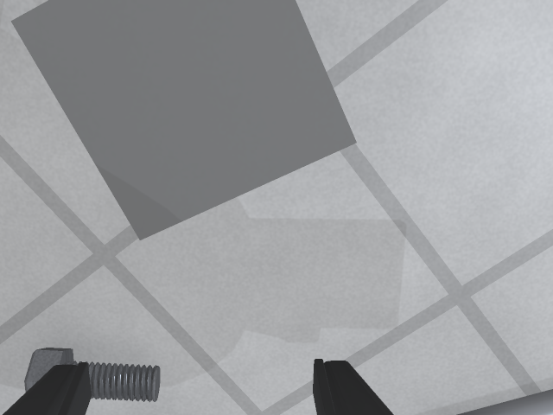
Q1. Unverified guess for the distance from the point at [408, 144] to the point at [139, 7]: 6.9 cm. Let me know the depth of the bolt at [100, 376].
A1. Roughly 12.3 cm

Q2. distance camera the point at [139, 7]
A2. Roughly 7.3 cm

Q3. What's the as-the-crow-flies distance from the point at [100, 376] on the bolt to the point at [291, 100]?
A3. Roughly 7.9 cm

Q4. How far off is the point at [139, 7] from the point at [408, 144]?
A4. Roughly 6.2 cm

